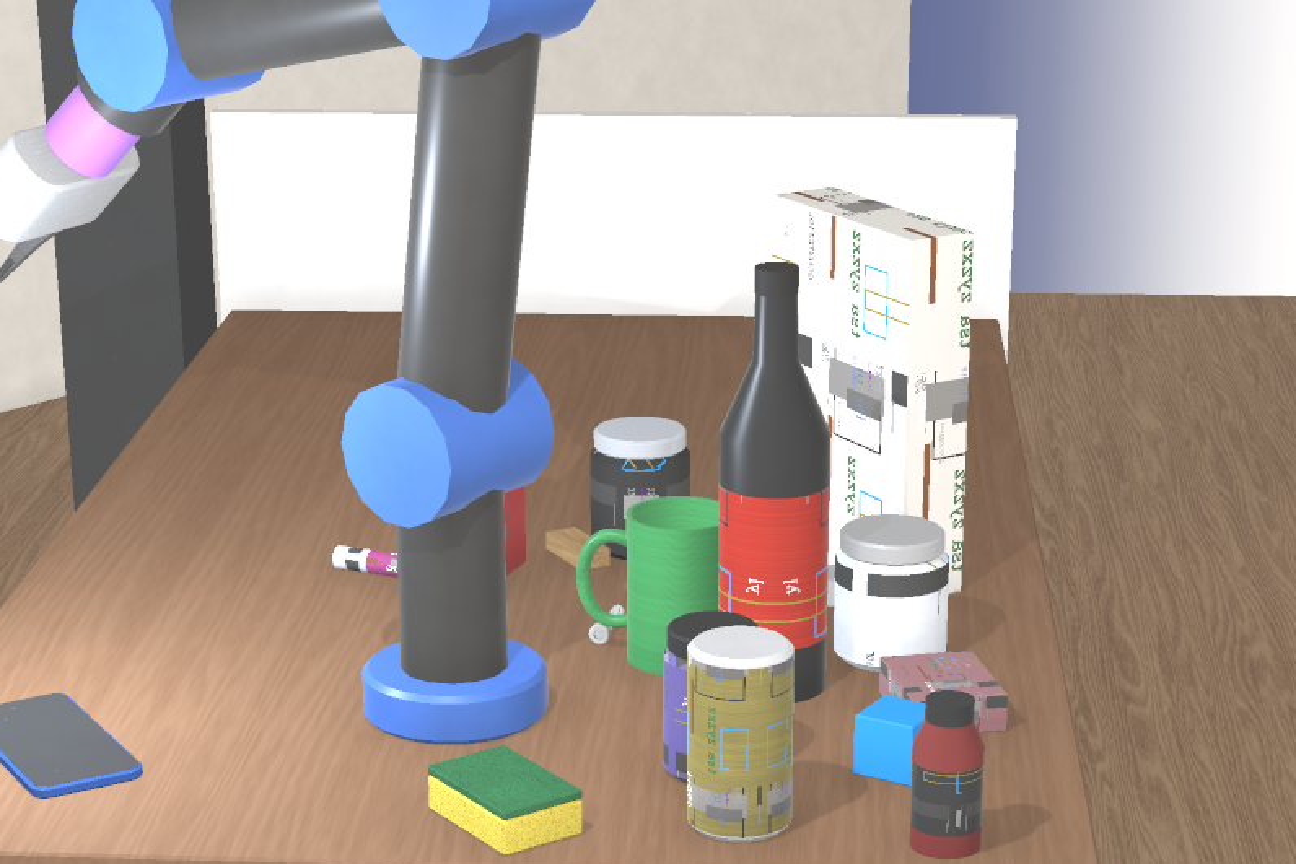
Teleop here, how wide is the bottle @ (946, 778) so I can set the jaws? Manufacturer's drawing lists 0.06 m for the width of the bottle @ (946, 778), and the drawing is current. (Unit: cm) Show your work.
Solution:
Physical size ≈ 6.0 cm, as given
So the width is 6.0 cm.
